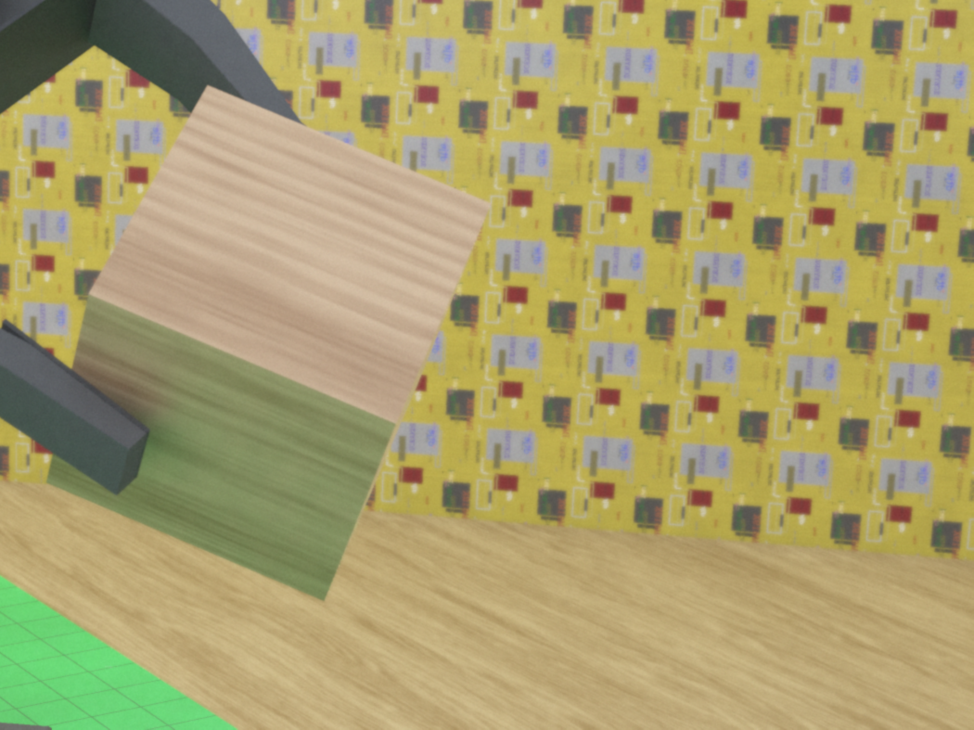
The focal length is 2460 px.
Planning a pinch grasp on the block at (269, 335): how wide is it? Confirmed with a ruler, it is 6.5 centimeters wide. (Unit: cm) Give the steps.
Actual span = 6.5 cm (your figure)
No estimate is needed, so the answer is 6.5 cm.
